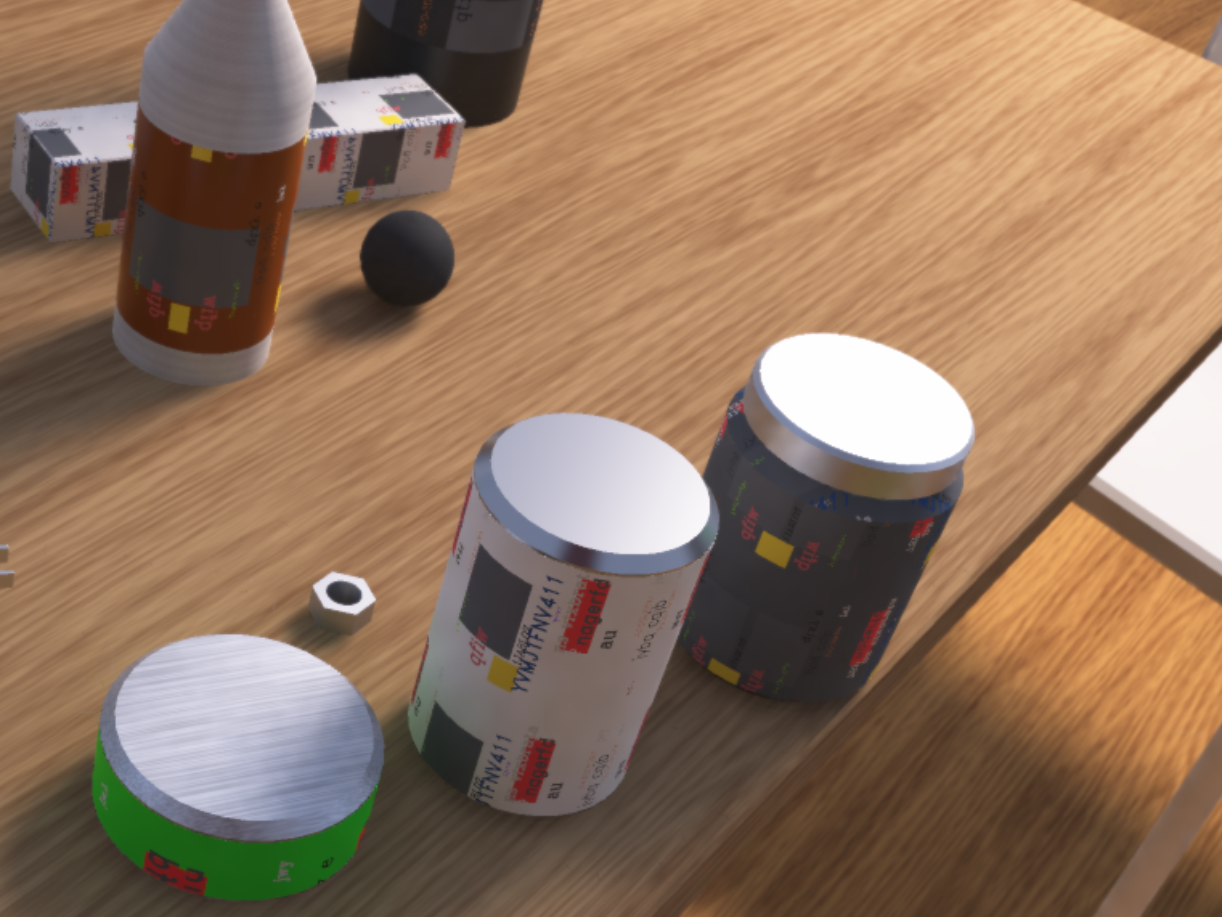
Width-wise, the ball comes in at 3.8 cm.
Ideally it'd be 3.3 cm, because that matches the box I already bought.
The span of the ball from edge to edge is 3.8 cm.
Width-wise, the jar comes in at 7.8 cm.
